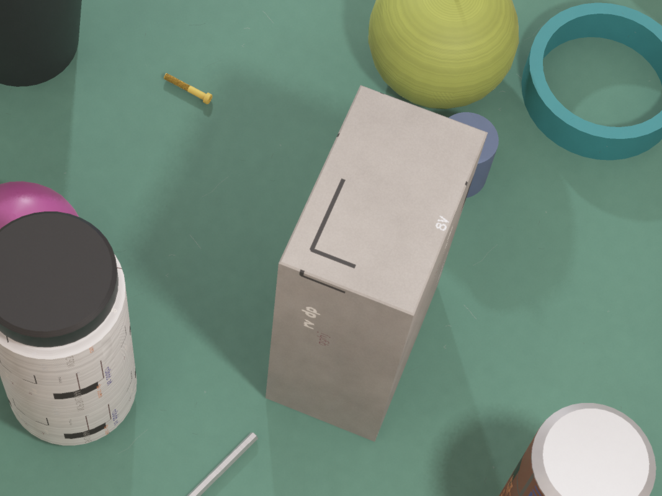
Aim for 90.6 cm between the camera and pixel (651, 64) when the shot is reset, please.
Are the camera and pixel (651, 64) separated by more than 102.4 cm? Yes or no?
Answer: No.
